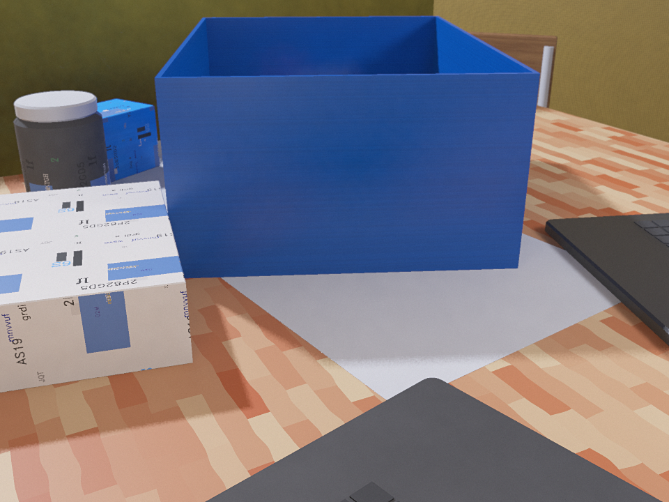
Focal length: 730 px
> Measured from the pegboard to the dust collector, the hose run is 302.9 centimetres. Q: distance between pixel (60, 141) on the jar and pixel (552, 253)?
48 centimetres
